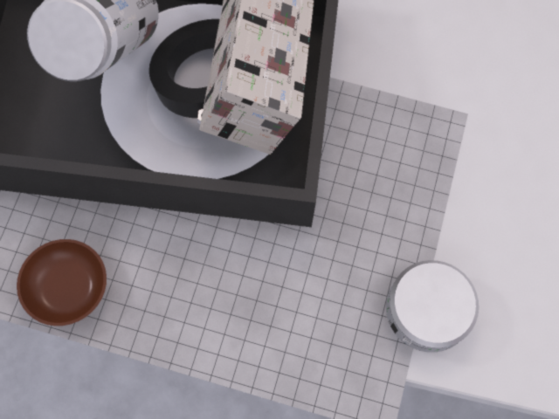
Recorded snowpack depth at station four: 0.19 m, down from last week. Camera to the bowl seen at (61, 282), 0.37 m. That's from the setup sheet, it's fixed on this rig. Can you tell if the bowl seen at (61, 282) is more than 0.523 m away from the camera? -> Nope.
